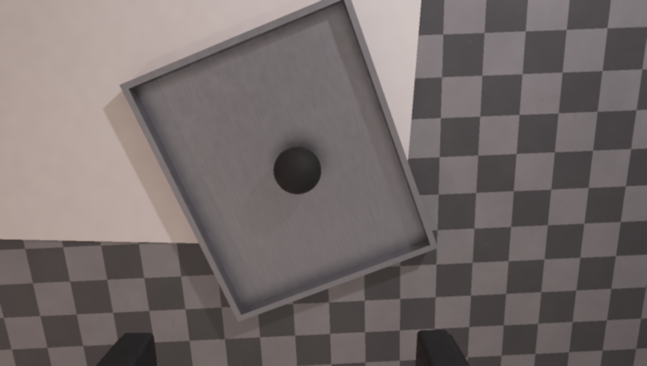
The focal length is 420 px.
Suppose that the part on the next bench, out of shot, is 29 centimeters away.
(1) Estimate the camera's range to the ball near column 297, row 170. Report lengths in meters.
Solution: 0.326 m
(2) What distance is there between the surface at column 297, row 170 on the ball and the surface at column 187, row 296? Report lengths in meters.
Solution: 0.177 m
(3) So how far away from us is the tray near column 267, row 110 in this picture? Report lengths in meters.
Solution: 0.354 m
